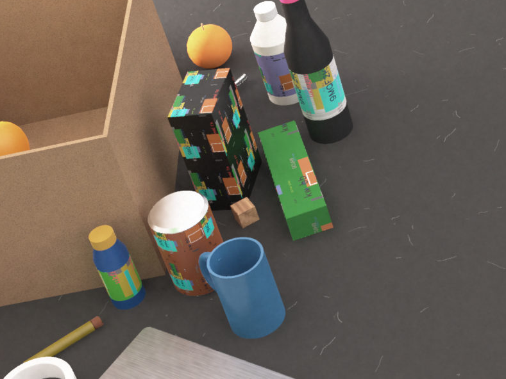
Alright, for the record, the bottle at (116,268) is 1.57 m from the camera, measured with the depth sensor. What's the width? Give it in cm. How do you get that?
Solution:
Distance ≈ 157.0 cm (your figure)
Edge pixels: (99, 274), (131, 260)
Size in pixels = √((131 − 99)² + (274 − 260)²) = 35 px
Focal length ≈ 1330 px
Real size = distance × size in pixels ÷ focal length = 157.0 × 35 ÷ 1330 = 4.1 cm
